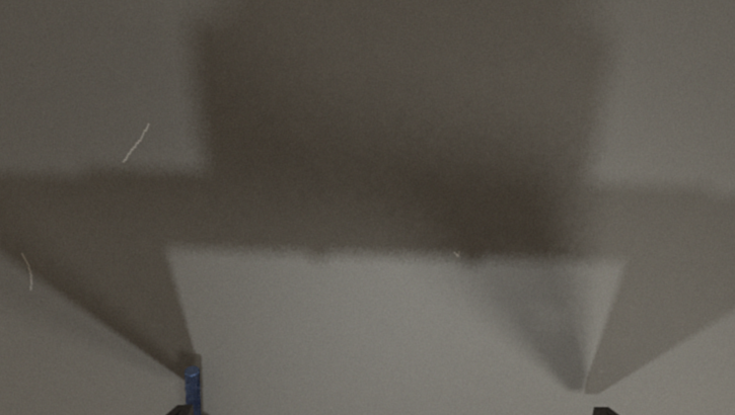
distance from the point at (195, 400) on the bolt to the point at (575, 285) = 0.106 m
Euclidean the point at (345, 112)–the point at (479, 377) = 0.082 m
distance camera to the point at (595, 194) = 0.122 m
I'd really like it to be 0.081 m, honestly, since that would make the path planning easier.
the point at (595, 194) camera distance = 0.122 m
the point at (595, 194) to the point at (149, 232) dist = 0.11 m
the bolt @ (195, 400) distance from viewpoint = 0.139 m
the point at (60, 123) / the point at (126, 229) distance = 0.029 m
